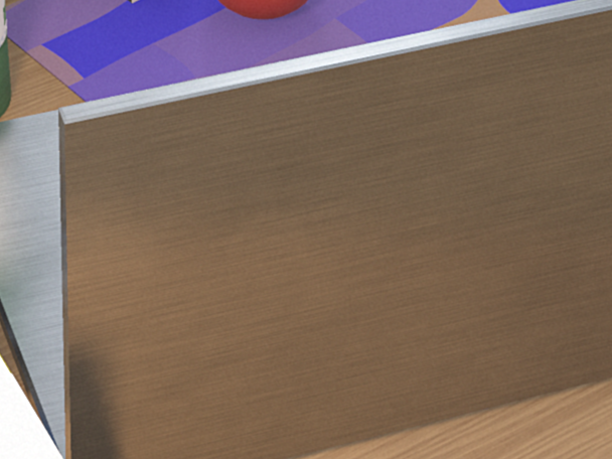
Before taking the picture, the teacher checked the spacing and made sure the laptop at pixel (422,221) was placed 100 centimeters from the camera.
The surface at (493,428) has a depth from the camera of 110.7 centimeters.
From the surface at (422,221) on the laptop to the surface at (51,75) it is 34.3 centimeters.
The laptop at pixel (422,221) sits 100 centimeters from the camera.
